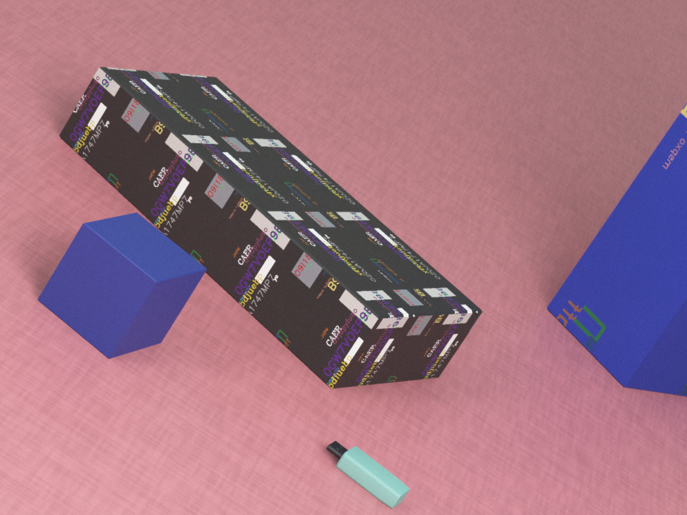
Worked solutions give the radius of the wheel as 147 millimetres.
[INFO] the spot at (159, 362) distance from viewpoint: 934 millimetres.
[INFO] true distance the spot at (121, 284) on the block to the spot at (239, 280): 122 millimetres.
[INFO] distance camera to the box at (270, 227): 1015 millimetres.
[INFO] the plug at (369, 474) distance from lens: 936 millimetres.
